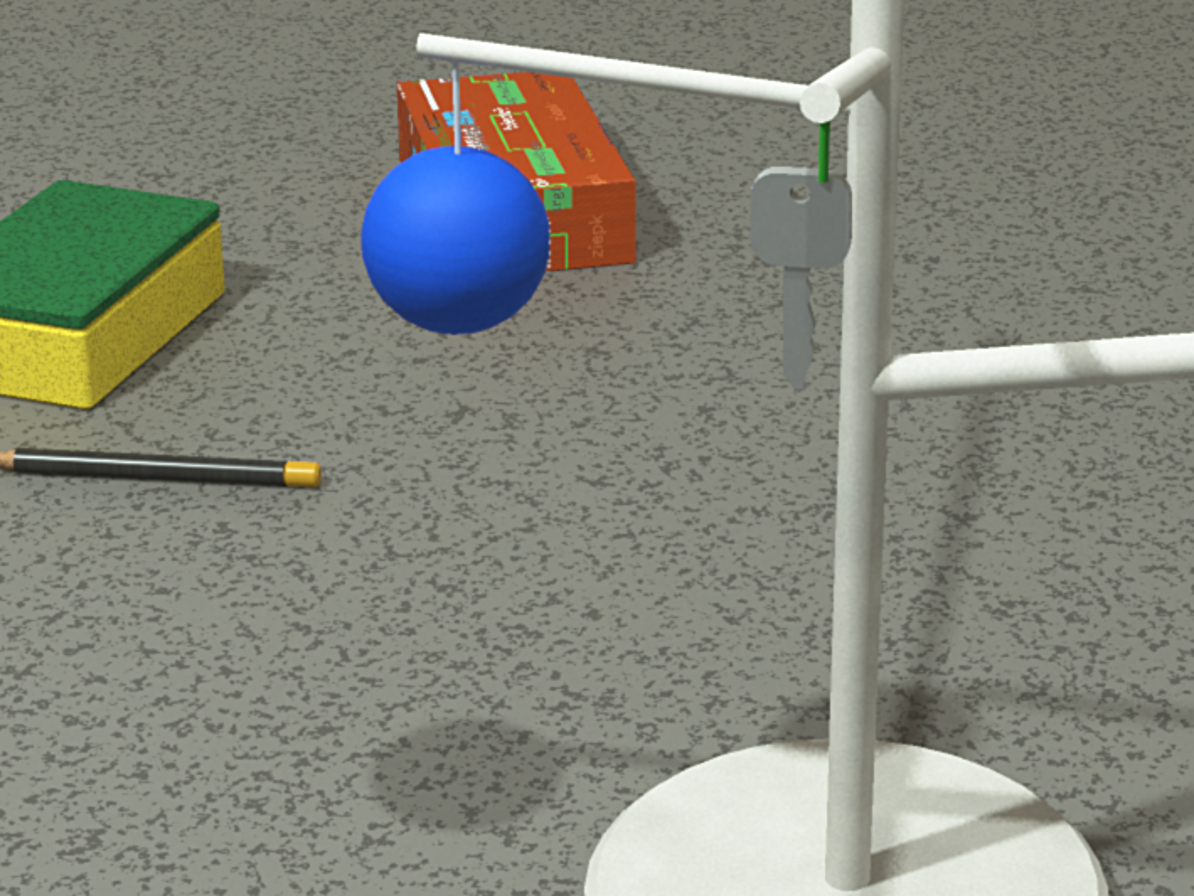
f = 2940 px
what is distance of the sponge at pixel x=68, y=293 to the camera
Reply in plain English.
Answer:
Approximately 38.3 inches.
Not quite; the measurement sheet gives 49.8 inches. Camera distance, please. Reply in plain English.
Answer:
Depth: 49.8 inches.
